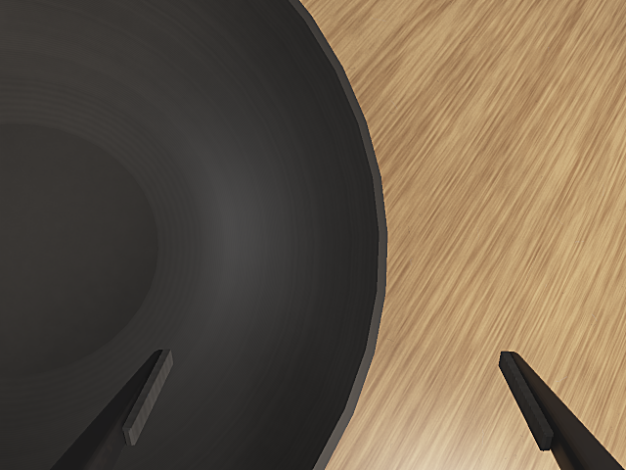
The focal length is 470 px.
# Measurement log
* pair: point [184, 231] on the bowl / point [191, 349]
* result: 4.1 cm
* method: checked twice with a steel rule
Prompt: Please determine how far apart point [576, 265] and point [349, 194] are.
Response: around 17.4 cm

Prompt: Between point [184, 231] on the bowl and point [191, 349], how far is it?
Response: 4.1 cm

